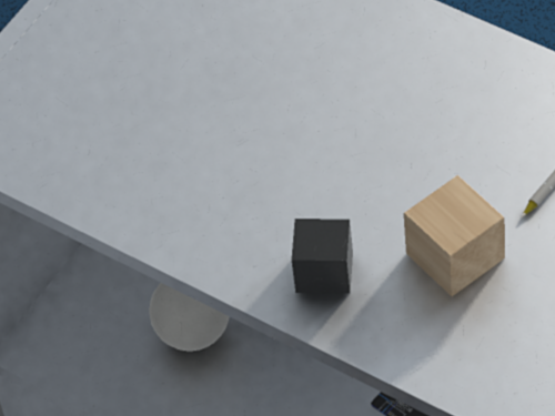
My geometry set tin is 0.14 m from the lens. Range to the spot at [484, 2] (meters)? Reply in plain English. The spot at [484, 2] sits about 3.53 m away.
